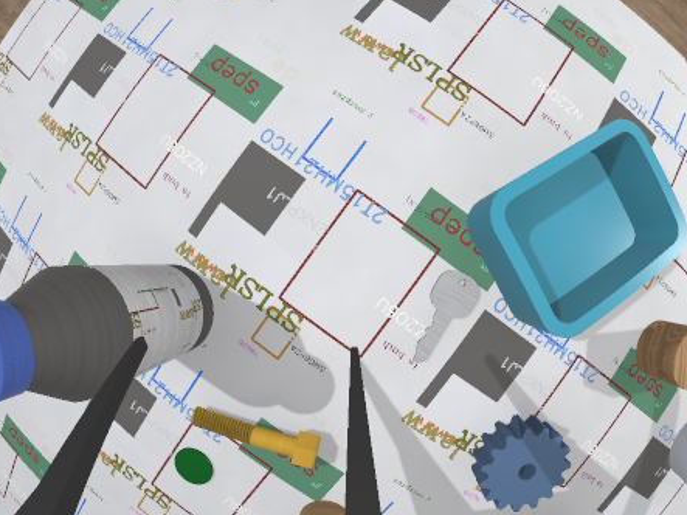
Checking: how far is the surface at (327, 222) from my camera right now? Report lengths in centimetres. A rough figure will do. Approx. 22 cm.
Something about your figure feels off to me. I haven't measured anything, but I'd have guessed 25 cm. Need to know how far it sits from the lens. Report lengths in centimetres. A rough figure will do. Approx. 22 cm.
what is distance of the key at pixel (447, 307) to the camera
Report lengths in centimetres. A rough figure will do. Approx. 21 cm.
